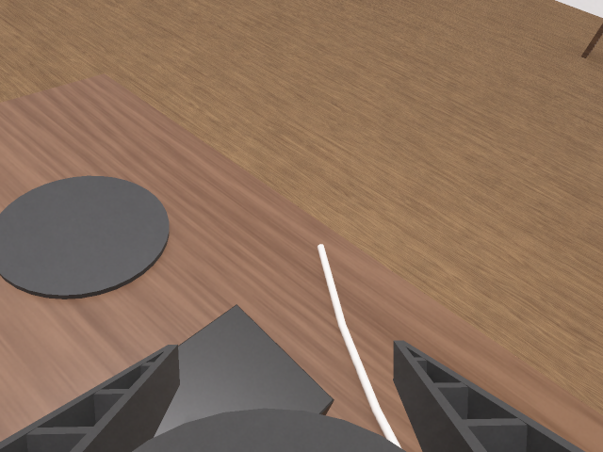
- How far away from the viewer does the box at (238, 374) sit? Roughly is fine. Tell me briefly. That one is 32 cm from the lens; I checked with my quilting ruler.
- According to the information above, 32 cm.
